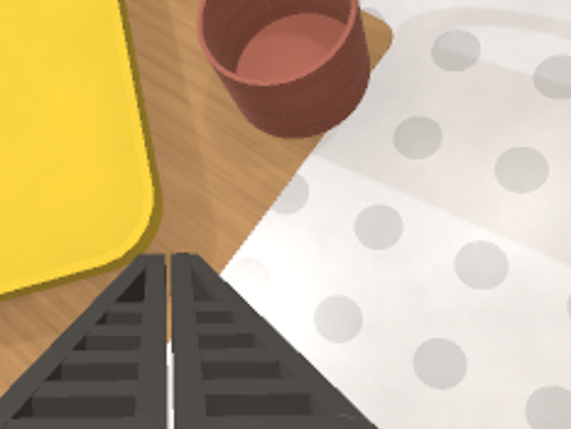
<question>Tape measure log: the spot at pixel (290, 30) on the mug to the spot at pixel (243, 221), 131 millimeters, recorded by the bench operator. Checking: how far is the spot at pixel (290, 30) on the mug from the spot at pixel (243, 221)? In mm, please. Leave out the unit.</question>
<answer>131</answer>
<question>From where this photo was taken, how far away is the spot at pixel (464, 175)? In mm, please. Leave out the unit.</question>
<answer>452</answer>
